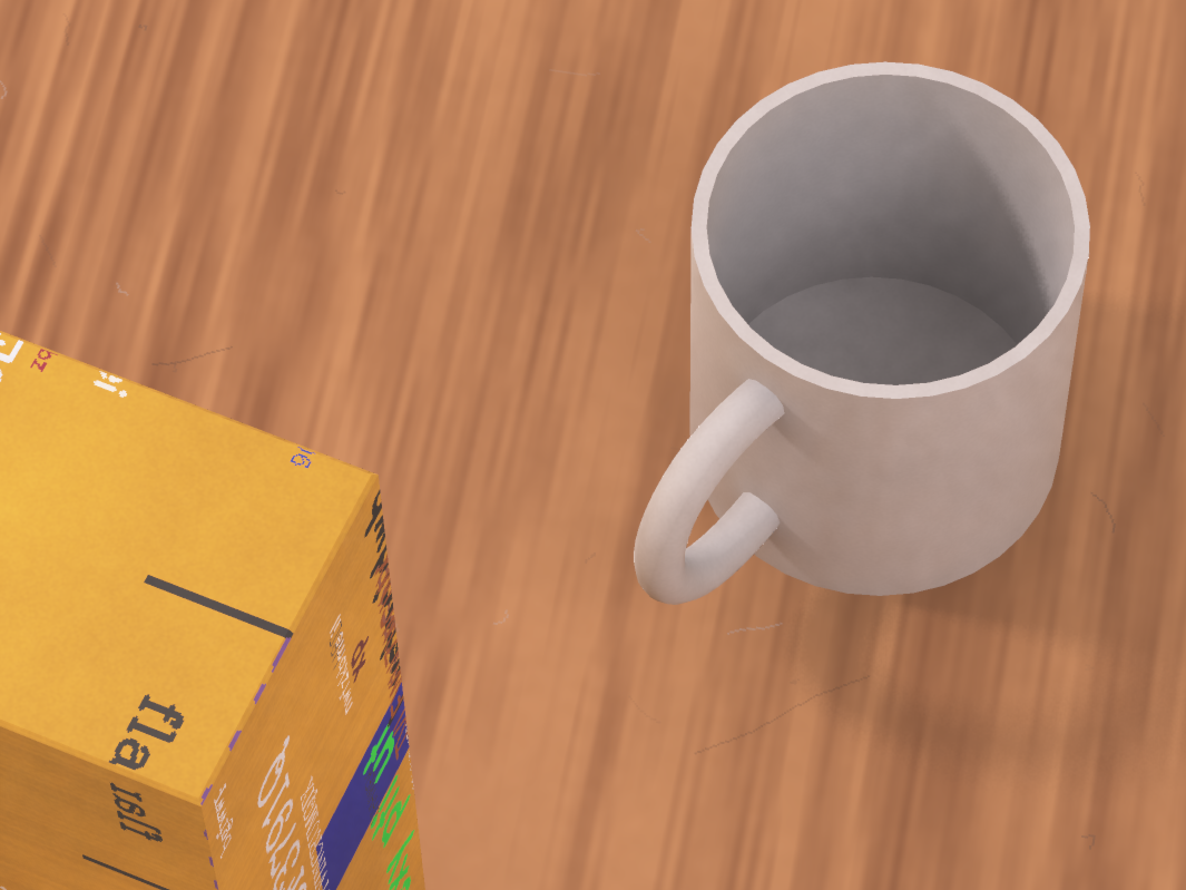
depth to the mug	97.7 cm
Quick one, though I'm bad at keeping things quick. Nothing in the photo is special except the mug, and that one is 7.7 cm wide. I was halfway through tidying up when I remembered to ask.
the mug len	11.1 cm
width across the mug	7.7 cm
